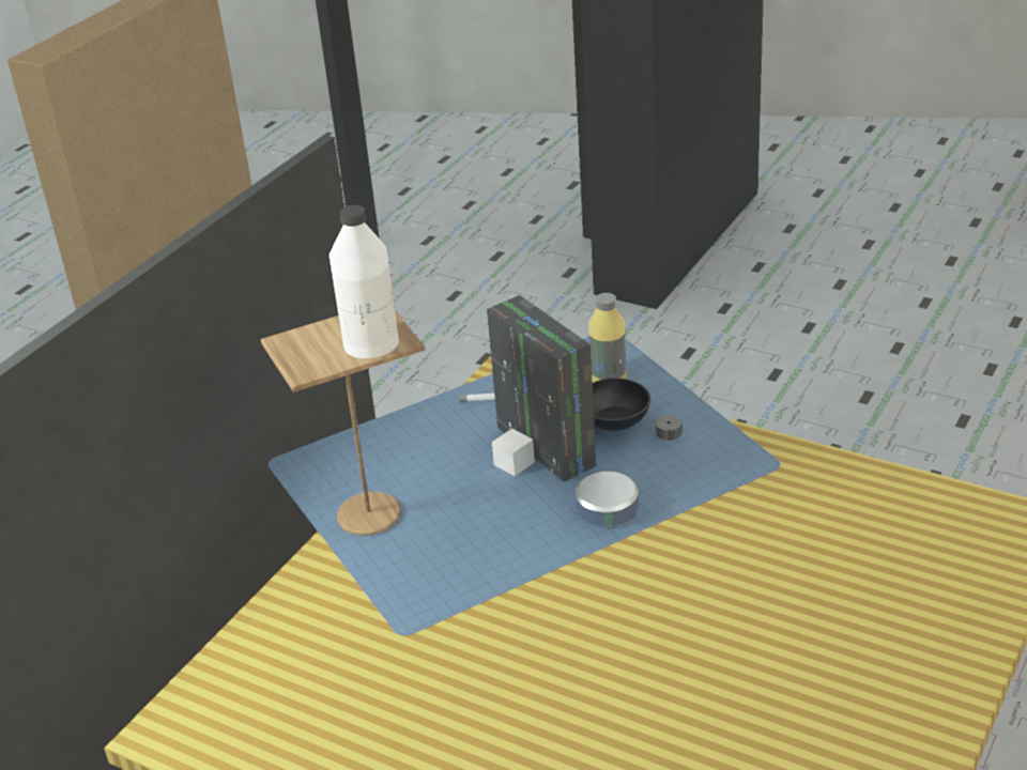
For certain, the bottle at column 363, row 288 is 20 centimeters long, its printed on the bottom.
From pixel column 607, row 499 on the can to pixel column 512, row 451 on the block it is 17 centimeters.
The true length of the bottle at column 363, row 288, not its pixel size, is 20 centimeters.
